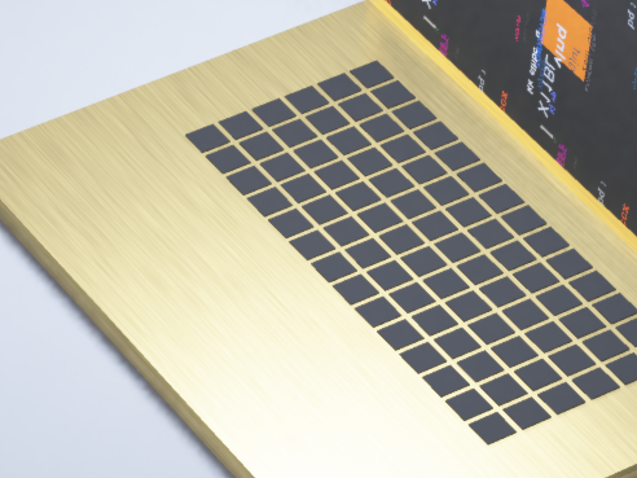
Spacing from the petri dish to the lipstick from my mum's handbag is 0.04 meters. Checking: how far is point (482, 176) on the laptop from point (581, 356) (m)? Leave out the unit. 0.14
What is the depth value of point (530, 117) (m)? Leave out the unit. 2.24
